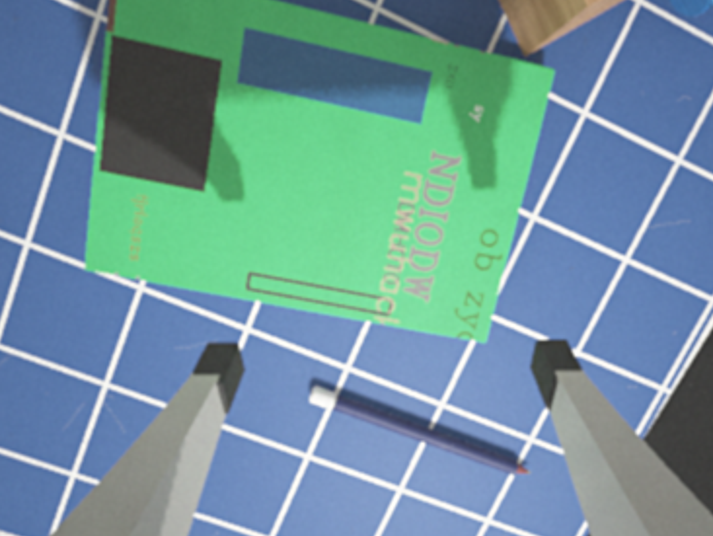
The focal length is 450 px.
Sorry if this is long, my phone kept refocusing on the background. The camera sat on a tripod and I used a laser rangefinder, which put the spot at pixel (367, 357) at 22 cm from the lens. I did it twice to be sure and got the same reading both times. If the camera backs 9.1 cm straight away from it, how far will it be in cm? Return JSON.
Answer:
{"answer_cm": 31.1}
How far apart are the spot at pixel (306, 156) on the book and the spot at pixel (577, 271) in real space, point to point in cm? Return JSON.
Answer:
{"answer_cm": 13.9}
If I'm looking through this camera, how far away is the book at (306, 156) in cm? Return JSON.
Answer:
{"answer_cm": 19}
